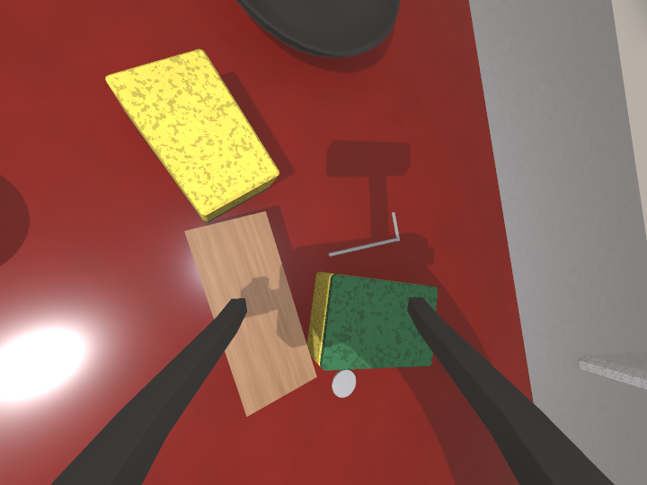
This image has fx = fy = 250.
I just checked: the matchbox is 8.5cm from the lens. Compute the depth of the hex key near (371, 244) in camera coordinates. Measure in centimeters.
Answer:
24.2
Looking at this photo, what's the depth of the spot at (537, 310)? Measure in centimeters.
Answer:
192.7
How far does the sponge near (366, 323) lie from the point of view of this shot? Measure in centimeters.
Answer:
19.6
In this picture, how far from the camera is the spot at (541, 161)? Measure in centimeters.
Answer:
205.2
